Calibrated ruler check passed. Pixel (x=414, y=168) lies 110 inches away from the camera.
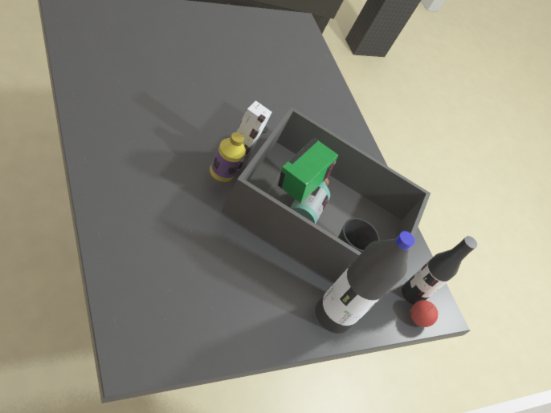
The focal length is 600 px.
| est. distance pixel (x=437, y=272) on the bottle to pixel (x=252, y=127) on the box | 19.8 inches |
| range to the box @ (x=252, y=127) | 52.3 inches |
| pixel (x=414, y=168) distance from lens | 110 inches |
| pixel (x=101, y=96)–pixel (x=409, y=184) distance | 29.8 inches |
